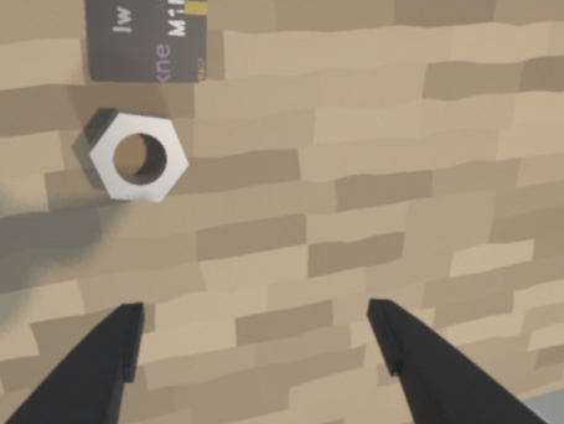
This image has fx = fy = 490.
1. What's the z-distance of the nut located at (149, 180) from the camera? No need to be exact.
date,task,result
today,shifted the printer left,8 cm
23 cm.
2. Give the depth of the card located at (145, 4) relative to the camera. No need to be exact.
22 cm.
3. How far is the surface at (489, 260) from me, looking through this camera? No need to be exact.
35 cm.
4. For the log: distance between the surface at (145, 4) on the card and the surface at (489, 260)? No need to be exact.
27 cm.
